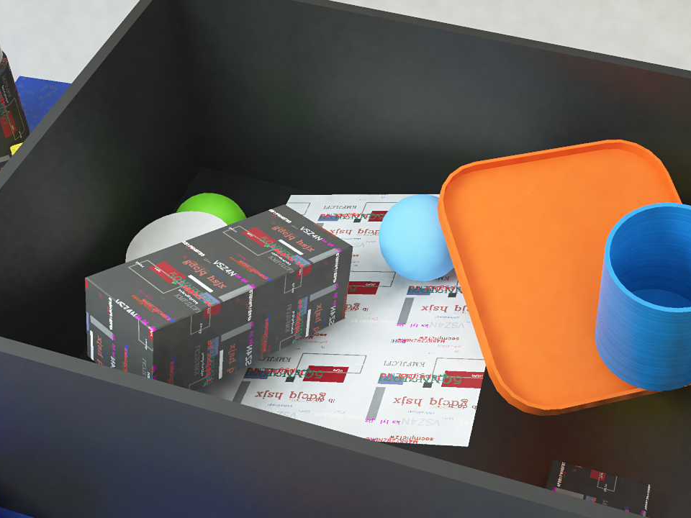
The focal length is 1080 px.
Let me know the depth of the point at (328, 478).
62.8 cm
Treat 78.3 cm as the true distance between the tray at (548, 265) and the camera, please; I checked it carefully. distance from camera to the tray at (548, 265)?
78.3 cm
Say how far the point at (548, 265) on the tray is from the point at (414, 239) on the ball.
10 cm
